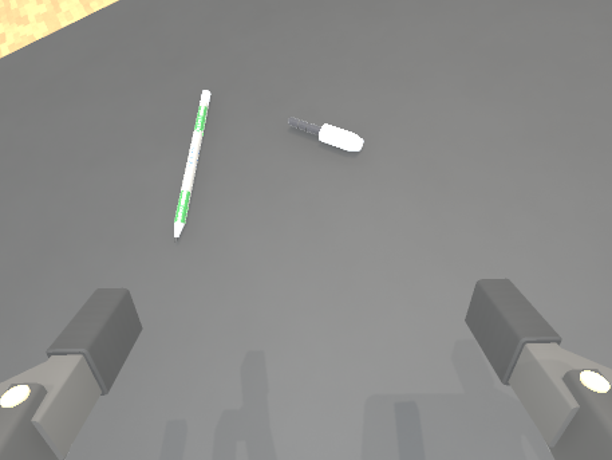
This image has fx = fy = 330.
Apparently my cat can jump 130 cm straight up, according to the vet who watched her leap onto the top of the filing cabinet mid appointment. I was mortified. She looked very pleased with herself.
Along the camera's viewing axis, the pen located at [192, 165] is 25 cm out.
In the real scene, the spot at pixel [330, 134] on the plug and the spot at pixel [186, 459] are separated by 21 cm, point to point.
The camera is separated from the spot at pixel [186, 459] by 16 cm.
